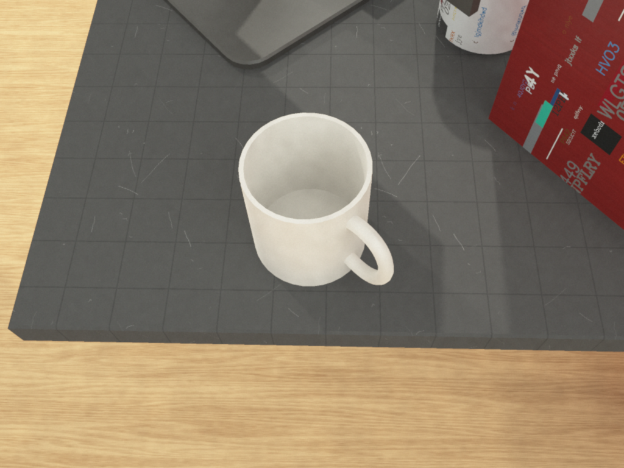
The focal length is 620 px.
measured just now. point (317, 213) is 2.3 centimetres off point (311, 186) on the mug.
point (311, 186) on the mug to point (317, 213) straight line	2.3 centimetres
